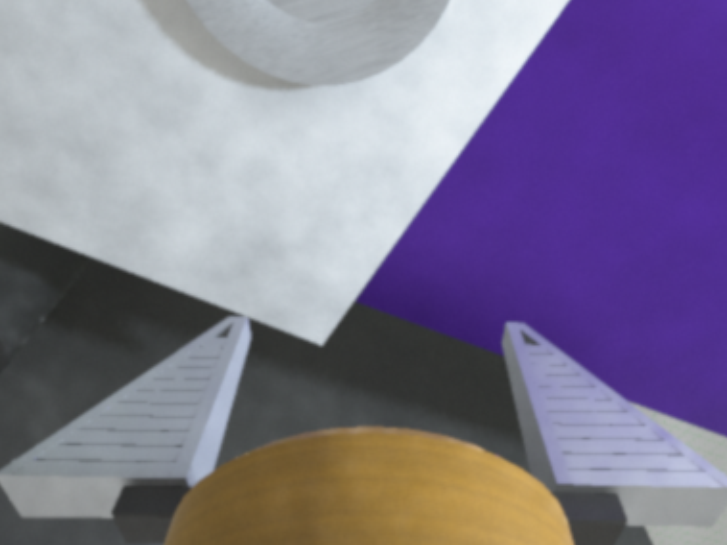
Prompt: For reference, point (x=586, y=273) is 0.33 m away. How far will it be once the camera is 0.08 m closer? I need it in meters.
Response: 0.25 m

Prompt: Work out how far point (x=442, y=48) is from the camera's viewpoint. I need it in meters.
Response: around 0.242 m

